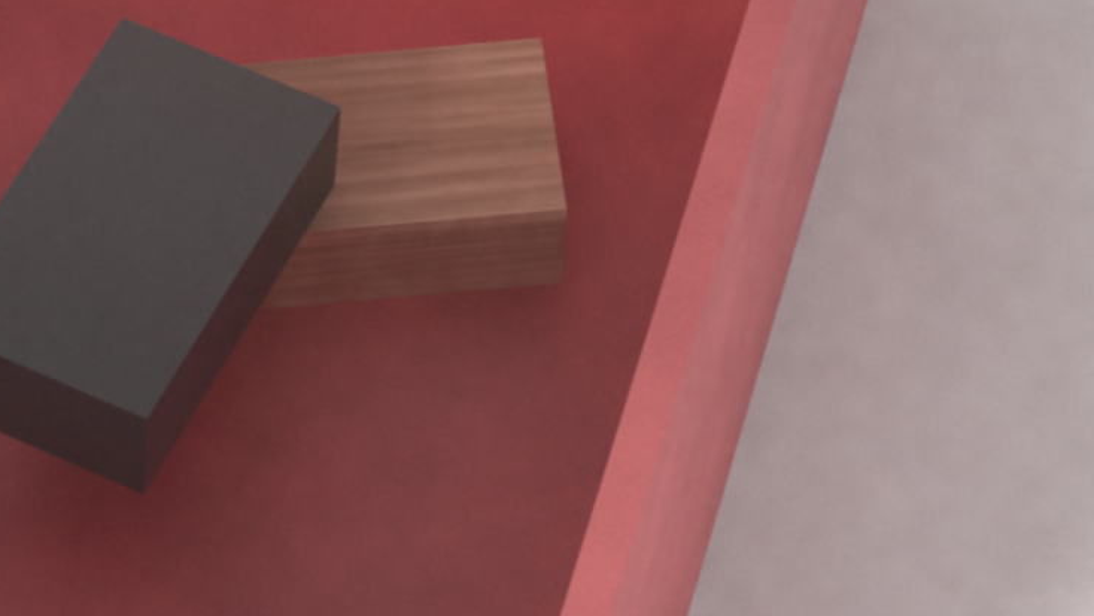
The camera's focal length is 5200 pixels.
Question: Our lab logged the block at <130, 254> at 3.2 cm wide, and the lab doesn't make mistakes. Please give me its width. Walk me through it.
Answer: True size: about 3.2 cm (as stated)
Answer: 3.2 cm
